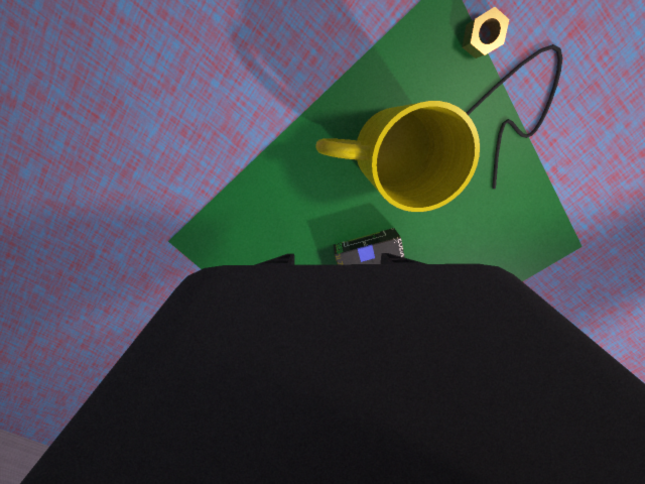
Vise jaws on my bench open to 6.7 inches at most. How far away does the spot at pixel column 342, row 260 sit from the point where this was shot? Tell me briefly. I'd estimate 10.6 inches.
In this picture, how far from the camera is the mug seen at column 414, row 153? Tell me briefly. It's roughly 9.8 inches from the lens.
